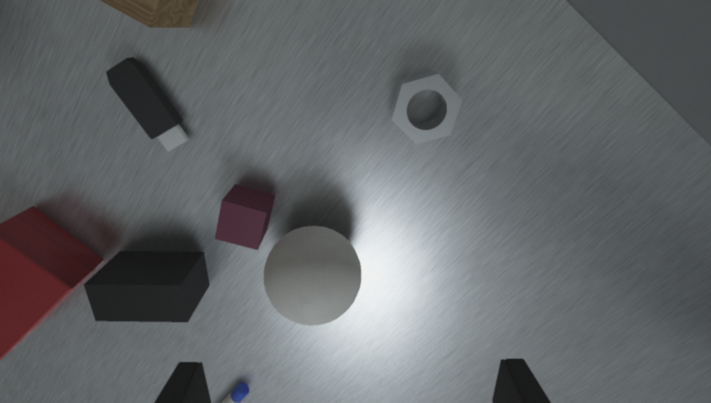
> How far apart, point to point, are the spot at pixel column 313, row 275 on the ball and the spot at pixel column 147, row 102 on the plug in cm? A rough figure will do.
13
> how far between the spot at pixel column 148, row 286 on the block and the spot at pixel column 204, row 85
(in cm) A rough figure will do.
12
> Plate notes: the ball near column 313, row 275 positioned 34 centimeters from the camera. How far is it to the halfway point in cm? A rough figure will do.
17
